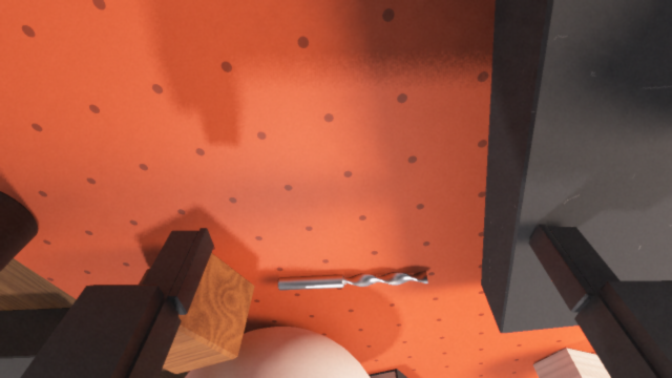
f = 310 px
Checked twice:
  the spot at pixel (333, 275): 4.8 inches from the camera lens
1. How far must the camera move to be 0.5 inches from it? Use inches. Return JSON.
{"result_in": 4.3}
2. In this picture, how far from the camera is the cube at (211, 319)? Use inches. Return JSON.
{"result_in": 4.1}
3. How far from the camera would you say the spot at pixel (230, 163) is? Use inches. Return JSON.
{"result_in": 3.5}
